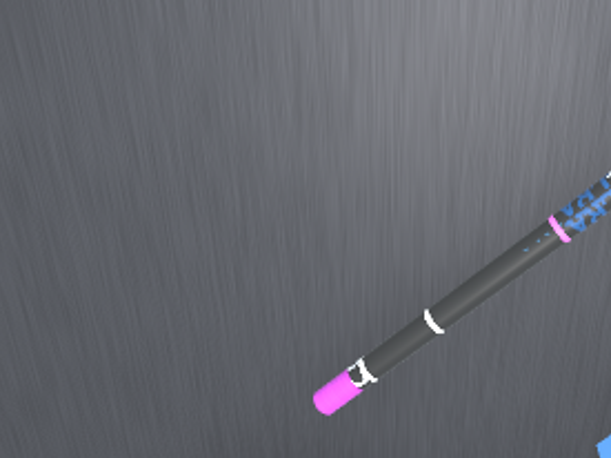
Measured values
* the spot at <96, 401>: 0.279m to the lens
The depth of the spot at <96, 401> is 0.279m.
